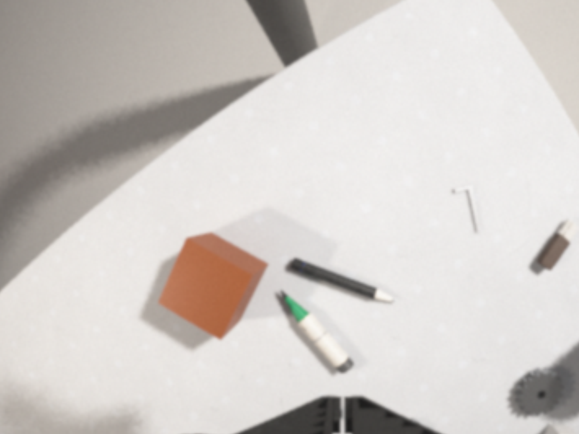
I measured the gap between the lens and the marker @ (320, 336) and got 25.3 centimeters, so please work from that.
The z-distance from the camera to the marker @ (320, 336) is 25.3 centimeters.
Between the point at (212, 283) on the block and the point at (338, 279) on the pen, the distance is 7.3 centimeters.
